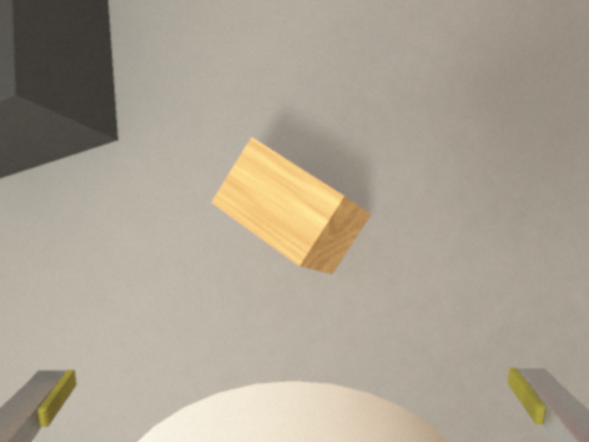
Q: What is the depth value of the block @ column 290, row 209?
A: 30.8 cm
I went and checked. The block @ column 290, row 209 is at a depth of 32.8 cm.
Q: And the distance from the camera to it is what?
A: 32.8 cm
